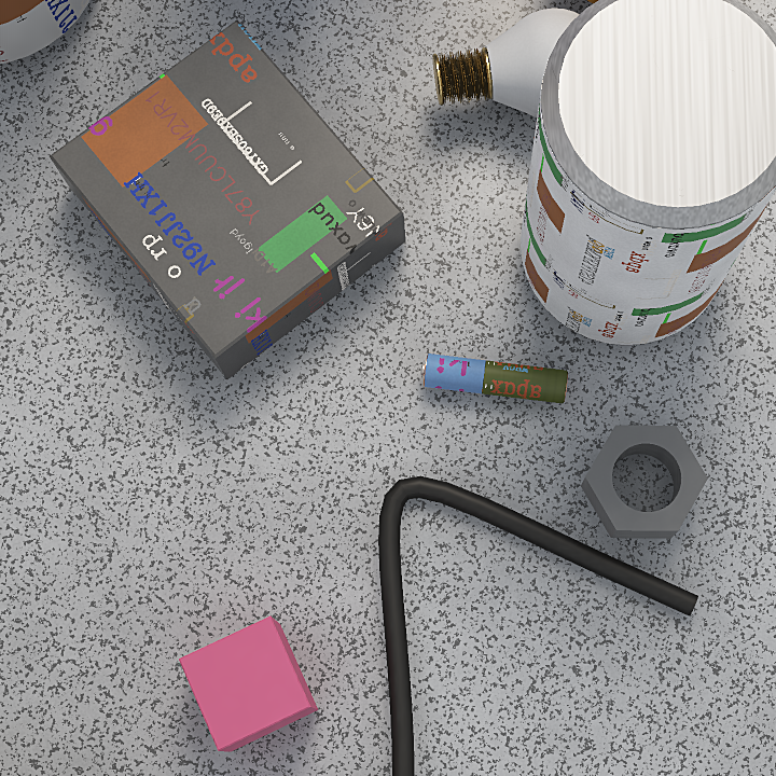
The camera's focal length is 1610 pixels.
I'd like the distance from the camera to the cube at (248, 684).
About 45.3 cm
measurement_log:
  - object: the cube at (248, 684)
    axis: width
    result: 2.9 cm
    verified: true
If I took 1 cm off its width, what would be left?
1.9 cm
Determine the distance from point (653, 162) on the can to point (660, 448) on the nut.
About 11.8 cm
